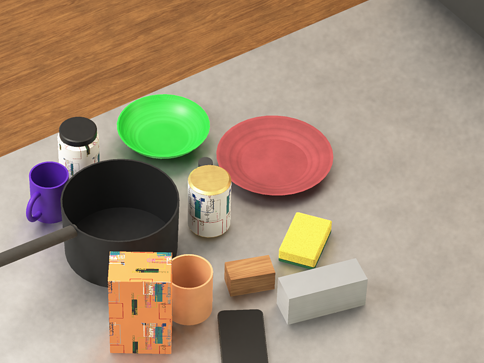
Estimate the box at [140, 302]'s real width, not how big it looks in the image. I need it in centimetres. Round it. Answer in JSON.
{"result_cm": 10}
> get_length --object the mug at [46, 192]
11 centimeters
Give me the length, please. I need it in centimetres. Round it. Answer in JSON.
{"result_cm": 11}
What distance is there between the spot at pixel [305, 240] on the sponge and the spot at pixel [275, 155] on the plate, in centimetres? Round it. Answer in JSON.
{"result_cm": 25}
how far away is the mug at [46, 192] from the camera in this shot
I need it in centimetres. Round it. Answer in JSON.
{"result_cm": 358}
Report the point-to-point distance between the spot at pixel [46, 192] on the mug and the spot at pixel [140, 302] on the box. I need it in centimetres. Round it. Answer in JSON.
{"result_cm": 36}
